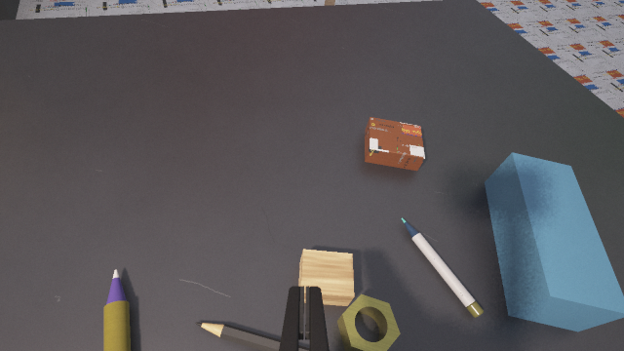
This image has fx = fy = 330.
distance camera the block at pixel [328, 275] The camera is 26.1 centimetres from the block at pixel [328, 275].
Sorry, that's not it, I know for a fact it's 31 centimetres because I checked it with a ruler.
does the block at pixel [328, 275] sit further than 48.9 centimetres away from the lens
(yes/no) No.
